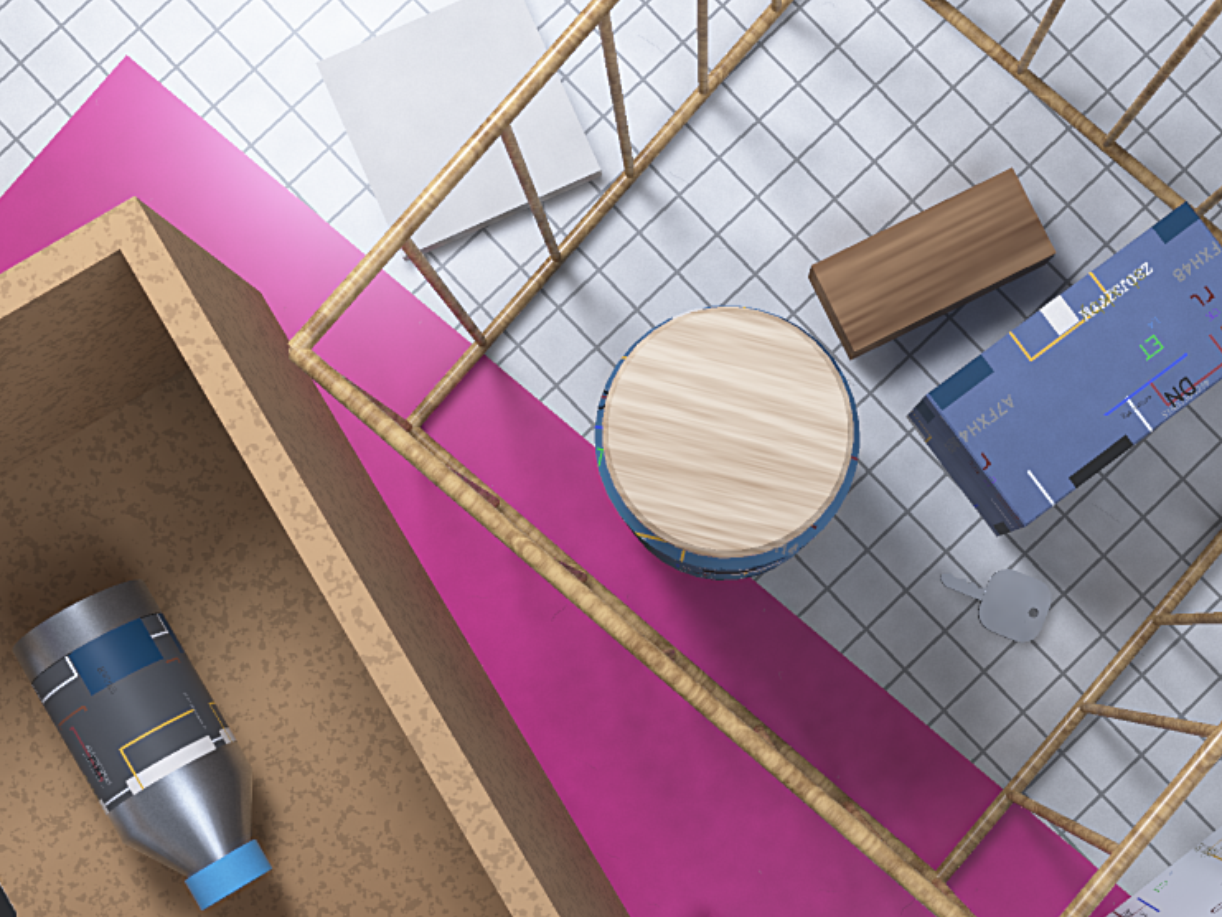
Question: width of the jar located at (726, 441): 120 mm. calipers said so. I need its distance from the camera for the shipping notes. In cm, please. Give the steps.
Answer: Real size ≈ 12.0 cm, as given
Endpoints: (626, 526), (825, 352)
Size in the image = sqrt((825 - 626)^2 + (526 - 352)^2) = 264 px
Focal length ≈ 1900 px
Depth = focal length * real size / size in the image = 1900 * 12.0 / 264 = 86.4 cm
